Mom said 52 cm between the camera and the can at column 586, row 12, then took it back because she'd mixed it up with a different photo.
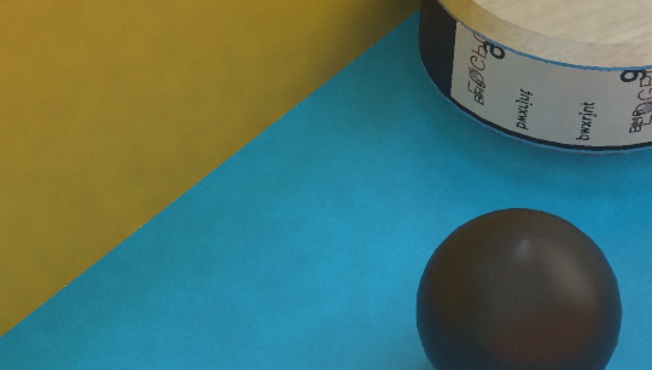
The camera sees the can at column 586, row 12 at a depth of 41.9 cm.
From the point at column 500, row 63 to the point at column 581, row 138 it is 2.8 cm.
